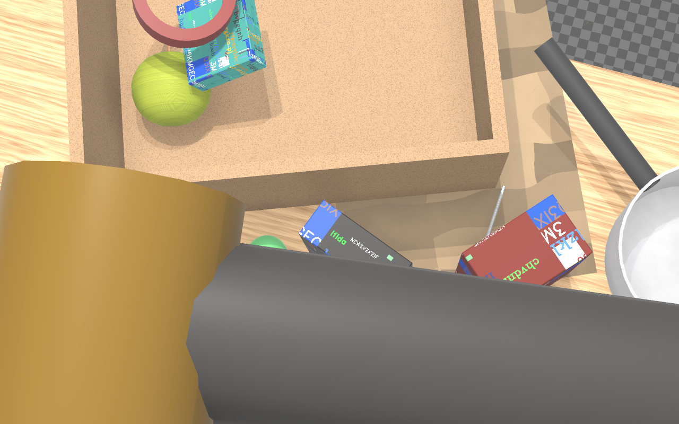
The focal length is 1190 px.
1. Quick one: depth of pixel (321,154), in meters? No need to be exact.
~1.25 m
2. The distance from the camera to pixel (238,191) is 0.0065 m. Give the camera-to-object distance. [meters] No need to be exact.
It looks closer to 1.14 m, so I'd double-check that 0.0065 m.
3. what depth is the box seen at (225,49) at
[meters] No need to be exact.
~1.17 m
